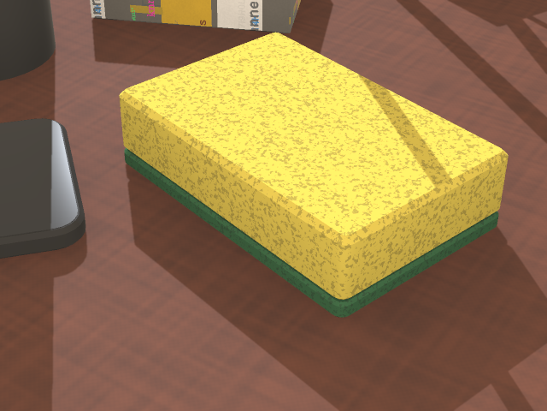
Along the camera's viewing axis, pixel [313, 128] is 0.344 metres out.
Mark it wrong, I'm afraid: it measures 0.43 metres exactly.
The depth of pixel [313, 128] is 0.43 metres.
